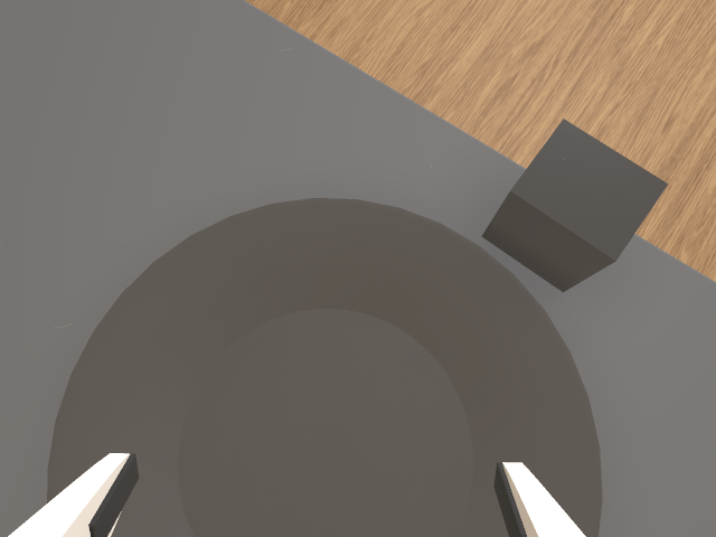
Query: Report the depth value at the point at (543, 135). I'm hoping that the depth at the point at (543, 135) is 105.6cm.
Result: Approx. 121.7cm
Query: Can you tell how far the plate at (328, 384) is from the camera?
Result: Approx. 24.6cm
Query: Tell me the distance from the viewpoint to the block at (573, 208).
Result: Approx. 20.4cm
